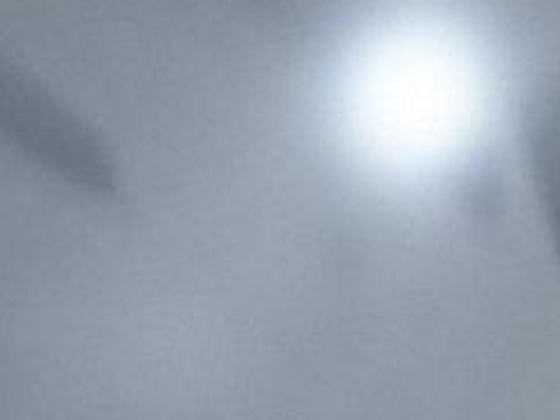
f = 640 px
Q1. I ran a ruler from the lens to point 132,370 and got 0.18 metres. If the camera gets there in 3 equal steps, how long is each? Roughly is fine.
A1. That would be 0.06 metres.

